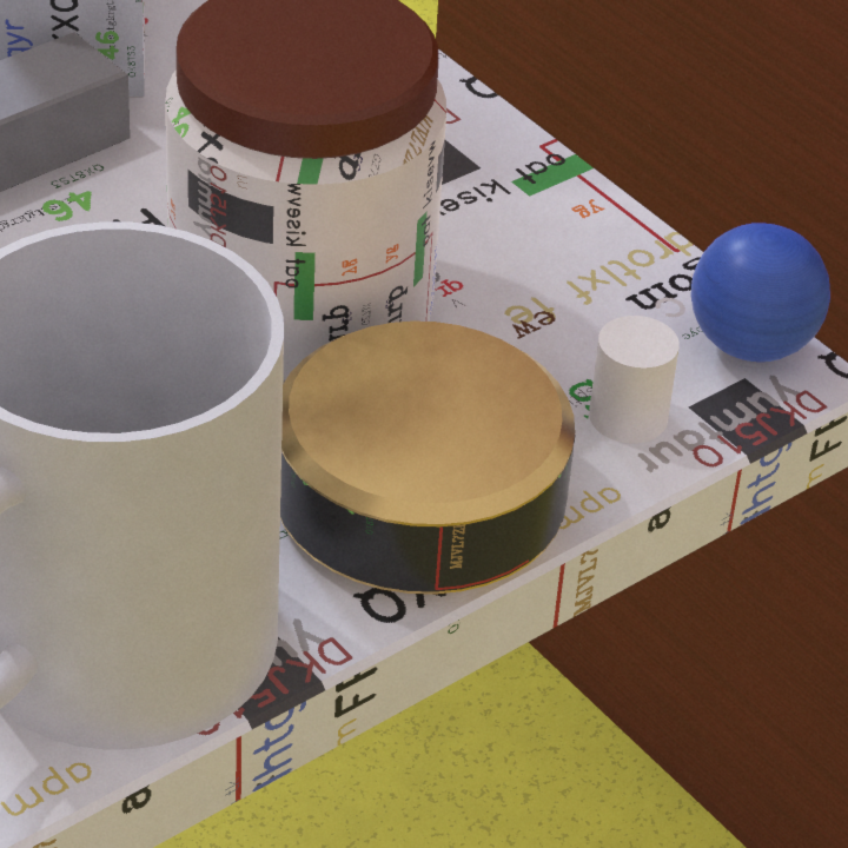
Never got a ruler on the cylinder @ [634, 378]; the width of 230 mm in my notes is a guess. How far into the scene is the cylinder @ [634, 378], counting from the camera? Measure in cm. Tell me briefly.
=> Close to 75.7 cm.
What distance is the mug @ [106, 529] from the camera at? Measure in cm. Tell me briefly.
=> I'd say 61.8 cm.
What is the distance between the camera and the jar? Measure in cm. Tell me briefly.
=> Estimated at 72.4 cm.
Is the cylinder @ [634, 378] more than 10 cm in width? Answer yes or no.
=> No
